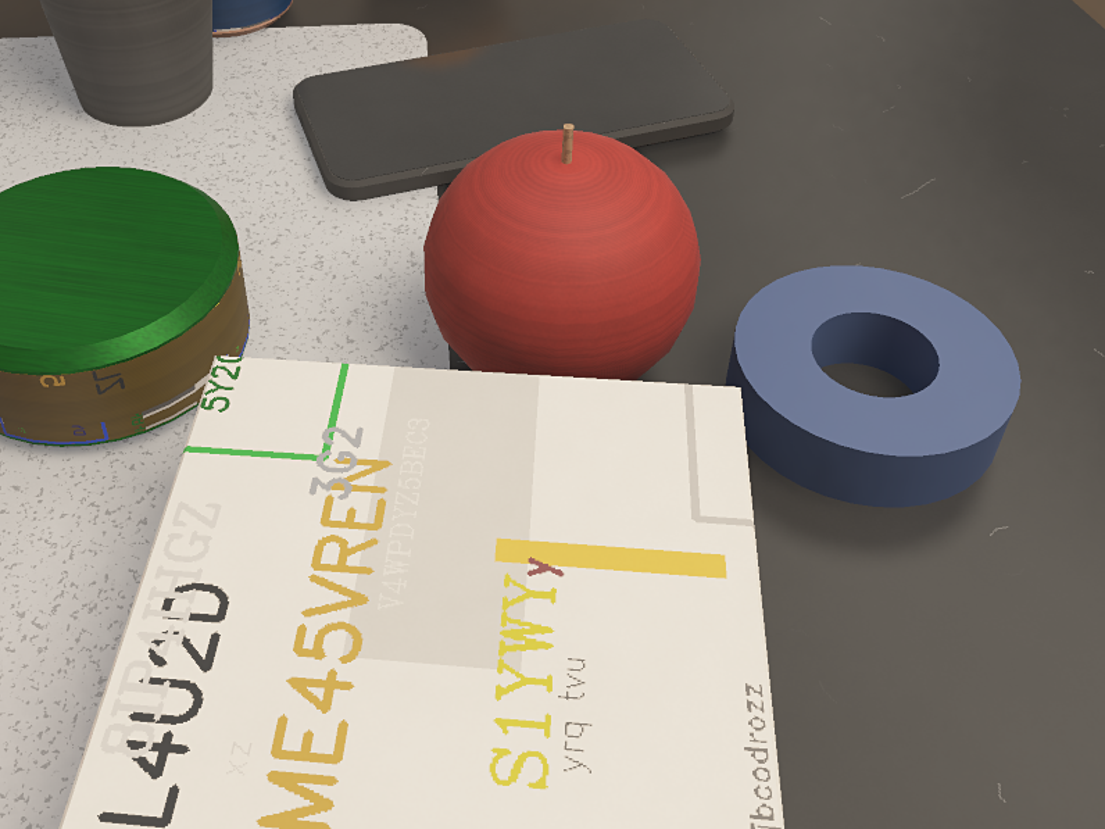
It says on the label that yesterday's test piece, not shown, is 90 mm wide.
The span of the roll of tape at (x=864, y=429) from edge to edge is 68 mm.
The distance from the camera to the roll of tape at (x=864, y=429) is 313 mm.
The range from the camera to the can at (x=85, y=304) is 328 mm.
